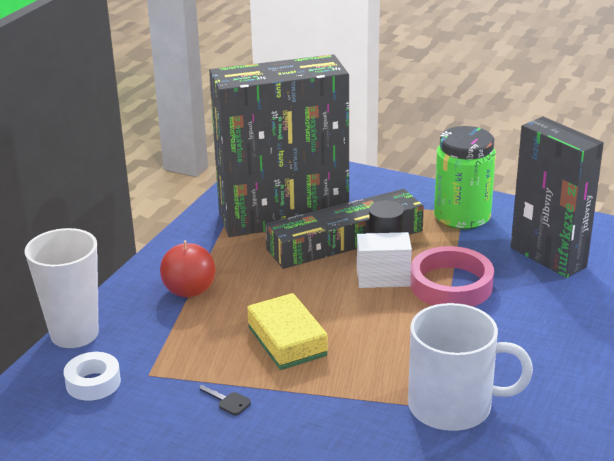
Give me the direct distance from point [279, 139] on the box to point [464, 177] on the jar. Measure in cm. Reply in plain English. In the real scene, point [279, 139] on the box and point [464, 177] on the jar are separated by 23.3 cm, point to point.
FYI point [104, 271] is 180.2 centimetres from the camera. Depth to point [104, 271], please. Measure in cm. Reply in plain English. In camera coordinates, point [104, 271] has a depth of 180.2 cm.
